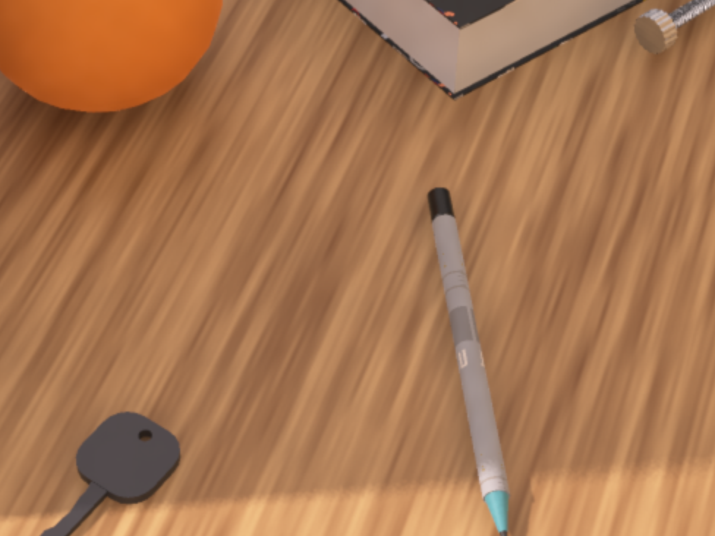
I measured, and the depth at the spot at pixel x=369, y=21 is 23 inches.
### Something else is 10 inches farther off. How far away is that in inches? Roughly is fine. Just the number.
33

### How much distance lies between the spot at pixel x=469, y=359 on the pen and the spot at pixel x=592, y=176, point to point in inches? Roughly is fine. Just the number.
4

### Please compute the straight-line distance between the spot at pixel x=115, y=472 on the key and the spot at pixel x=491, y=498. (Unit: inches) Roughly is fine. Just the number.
4

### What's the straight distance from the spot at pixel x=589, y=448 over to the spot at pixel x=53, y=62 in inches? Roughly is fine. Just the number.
8

